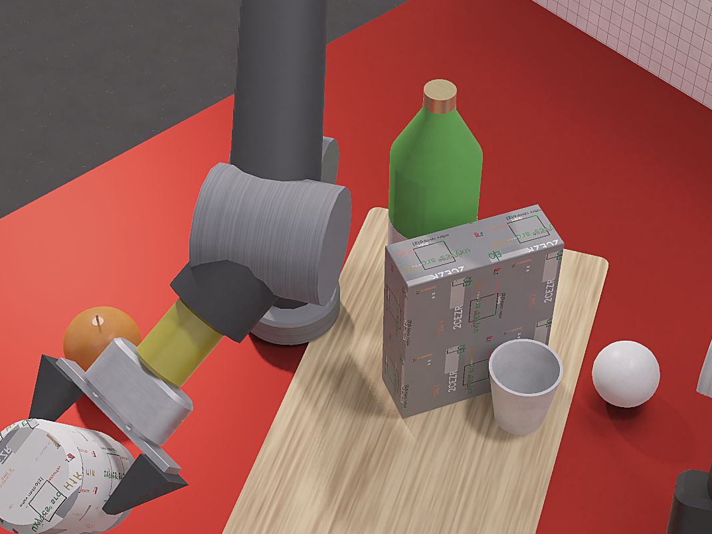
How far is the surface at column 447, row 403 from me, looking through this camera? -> About 139 cm.
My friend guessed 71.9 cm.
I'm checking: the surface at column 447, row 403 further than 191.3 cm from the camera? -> No.
